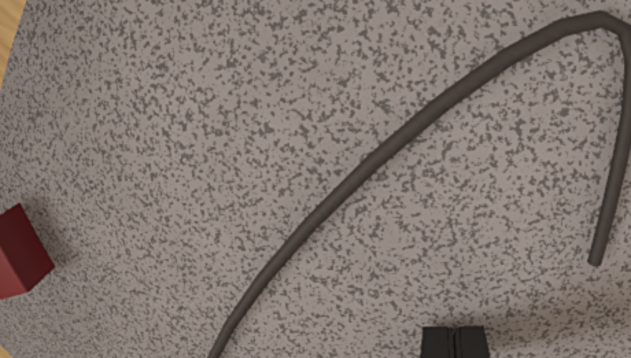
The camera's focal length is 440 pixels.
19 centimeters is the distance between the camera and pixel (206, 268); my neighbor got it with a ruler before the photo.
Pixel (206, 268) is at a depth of 19 centimeters.
